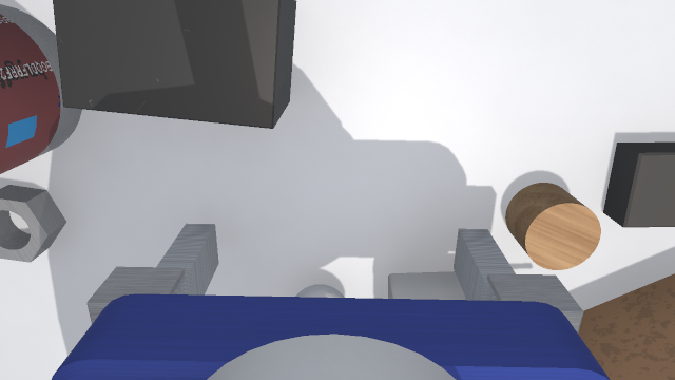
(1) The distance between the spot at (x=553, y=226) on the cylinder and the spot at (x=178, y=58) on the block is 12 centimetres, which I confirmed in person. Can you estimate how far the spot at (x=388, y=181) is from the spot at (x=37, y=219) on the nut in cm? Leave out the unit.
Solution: 12
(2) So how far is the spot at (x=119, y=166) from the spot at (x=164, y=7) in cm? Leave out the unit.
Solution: 7
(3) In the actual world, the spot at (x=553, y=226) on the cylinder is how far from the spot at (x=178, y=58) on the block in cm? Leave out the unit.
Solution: 12
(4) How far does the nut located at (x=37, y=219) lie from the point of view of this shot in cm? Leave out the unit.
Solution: 16
